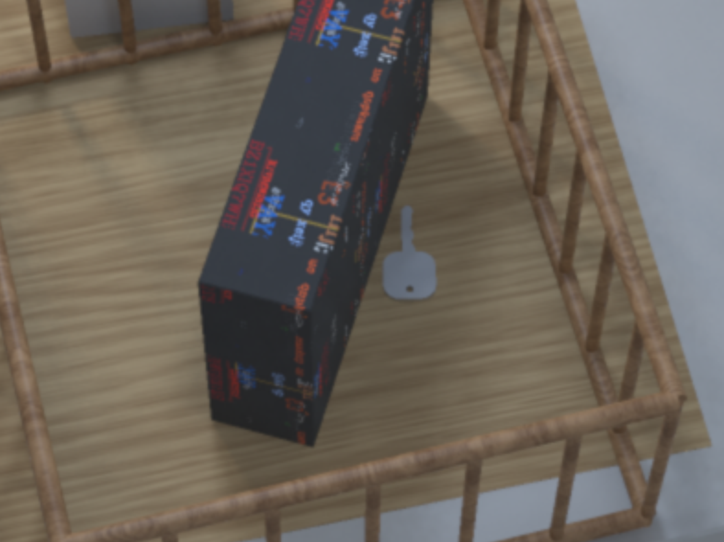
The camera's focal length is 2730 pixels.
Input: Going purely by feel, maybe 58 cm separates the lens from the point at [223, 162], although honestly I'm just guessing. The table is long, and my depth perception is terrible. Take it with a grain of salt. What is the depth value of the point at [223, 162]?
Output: 148 cm.
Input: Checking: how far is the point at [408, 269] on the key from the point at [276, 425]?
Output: 12 cm.
